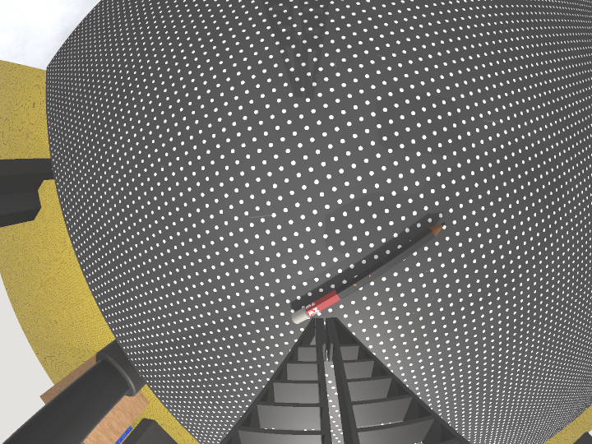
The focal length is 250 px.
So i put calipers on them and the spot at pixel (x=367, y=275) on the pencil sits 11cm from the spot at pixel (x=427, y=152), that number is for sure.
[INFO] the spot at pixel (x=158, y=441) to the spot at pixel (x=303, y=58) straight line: 238.8cm
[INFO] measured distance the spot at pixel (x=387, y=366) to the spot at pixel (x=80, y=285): 181.1cm
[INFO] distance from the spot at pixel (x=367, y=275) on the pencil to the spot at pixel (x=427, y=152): 11cm
